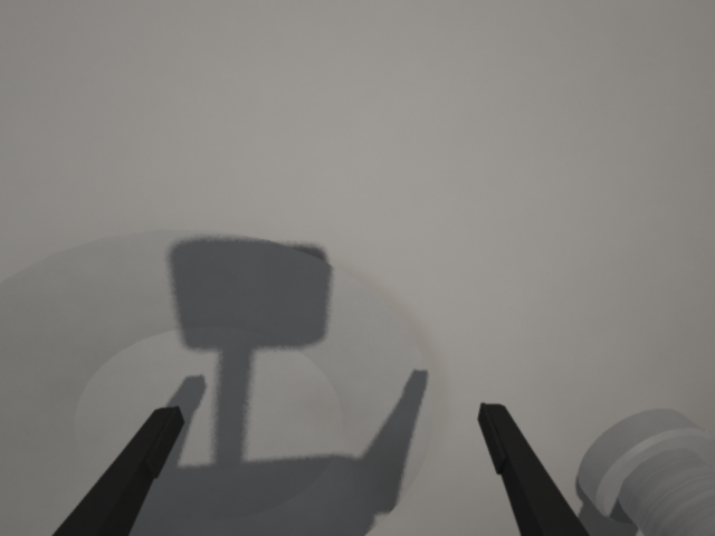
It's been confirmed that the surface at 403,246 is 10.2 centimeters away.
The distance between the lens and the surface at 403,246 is 10.2 centimeters.
